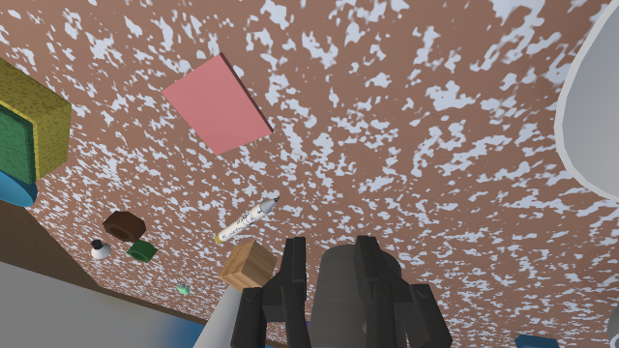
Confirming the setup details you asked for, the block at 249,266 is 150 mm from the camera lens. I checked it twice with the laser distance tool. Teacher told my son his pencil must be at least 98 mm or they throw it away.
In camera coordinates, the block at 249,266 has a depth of 150 mm.
